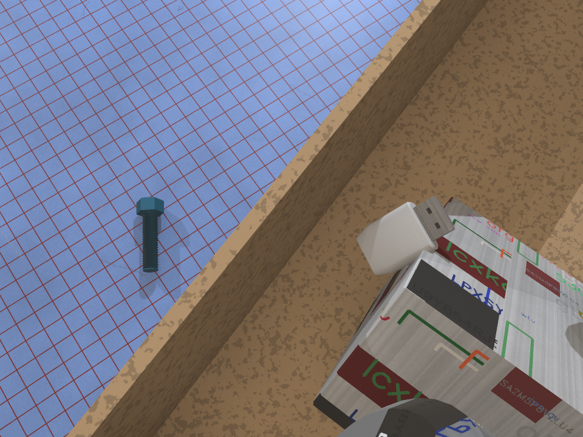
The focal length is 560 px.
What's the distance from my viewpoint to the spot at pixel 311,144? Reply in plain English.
It's about 18.3 centimeters away.
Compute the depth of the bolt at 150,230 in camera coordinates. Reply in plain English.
The bolt at 150,230 sits about 28.6 centimeters away.
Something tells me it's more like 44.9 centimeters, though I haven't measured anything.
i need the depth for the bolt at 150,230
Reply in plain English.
Estimated at 28.6 centimeters.
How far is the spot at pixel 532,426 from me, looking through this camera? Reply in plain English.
Somewhere near 17.2 centimeters.
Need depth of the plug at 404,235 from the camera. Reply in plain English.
The depth is 20.4 centimeters.
